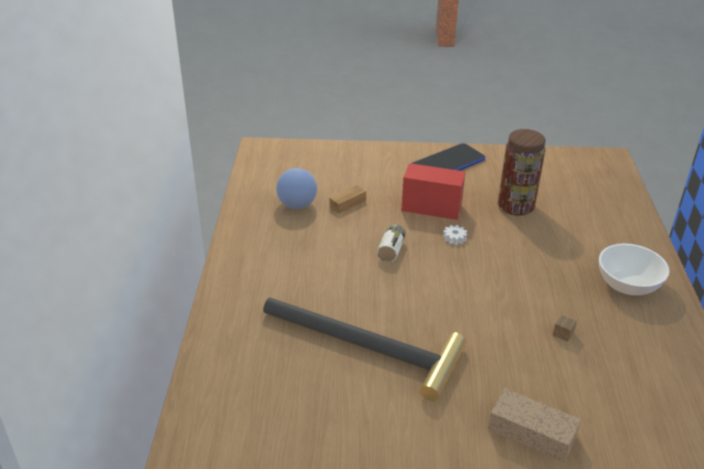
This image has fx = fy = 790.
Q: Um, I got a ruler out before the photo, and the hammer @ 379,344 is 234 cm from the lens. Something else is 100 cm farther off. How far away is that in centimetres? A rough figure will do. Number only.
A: 334
